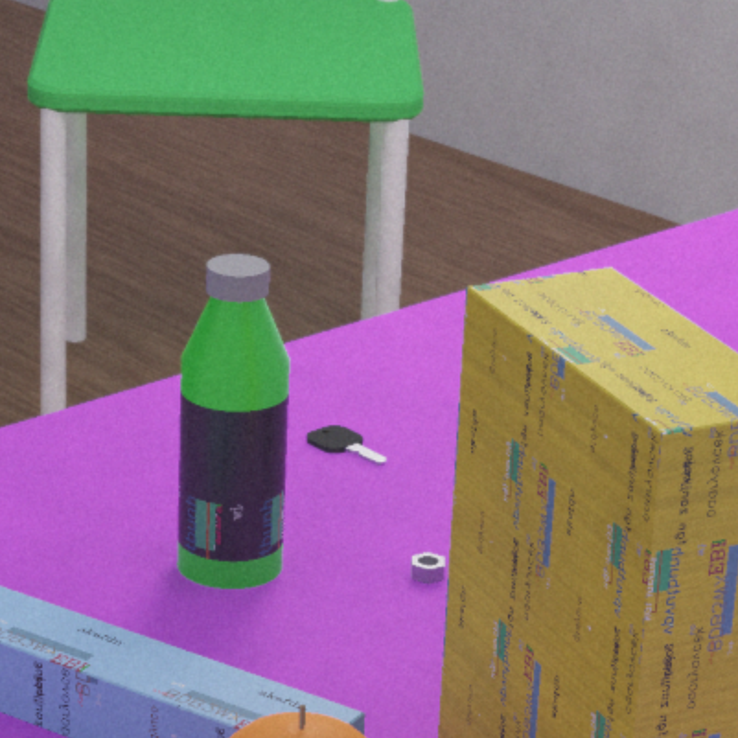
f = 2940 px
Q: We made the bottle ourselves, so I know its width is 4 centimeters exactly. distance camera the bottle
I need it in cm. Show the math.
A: Actual size = 4.0 cm, as given
Opposite edges: (181, 420), (286, 422)
Apparent size = √((286 − 181)² + (422 − 420)²) = 105 px
Depth = focal length × actual size / apparent size = 2940 × 4.0 / 105 = 112.0 cm
